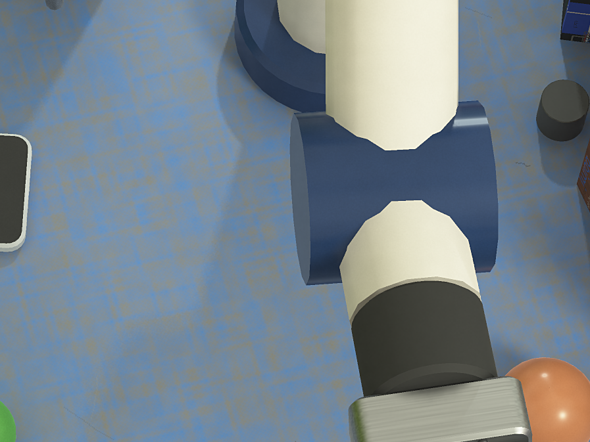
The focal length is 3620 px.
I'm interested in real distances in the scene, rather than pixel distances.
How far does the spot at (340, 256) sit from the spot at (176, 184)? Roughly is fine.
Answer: 1 ft
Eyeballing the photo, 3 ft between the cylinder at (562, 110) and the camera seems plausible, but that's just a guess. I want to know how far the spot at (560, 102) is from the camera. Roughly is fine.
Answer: 7 ft
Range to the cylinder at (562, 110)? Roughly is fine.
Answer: 7 ft
